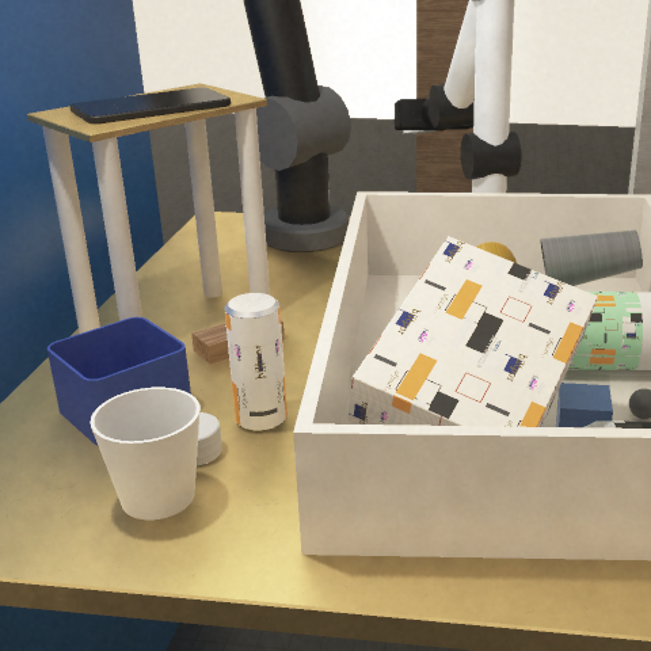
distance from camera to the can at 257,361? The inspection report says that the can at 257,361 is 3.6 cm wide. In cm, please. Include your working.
Physical span = 3.6 cm, as given
Edge pixels: (231, 364), (282, 359)
Span in the image = sqrt((282 - 231)^2 + (364 - 359)^2) = 51 px
Focal length ≈ 920 px
Depth = focal length * physical span / span in the image = 920 * 3.6 / 51 = 64.9 cm
